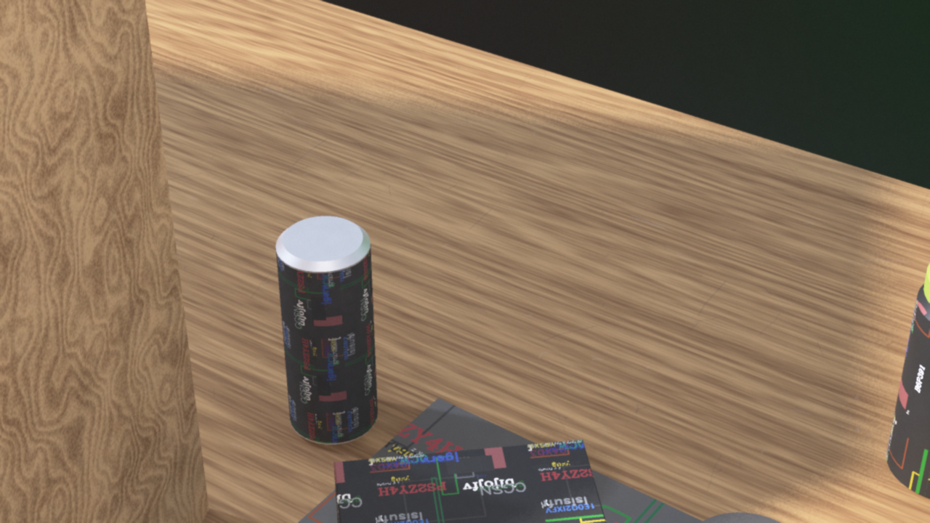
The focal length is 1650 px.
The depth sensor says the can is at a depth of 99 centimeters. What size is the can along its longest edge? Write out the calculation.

Depth ≈ 99.0 cm (as stated)
Edge pixels: (320, 217), (339, 444)
Span in the image = √((339 − 320)² + (444 − 217)²) = 228 px
Real span = depth × span in the image / focal length = 99.0 × 228 / 1650 = 13.7 cm
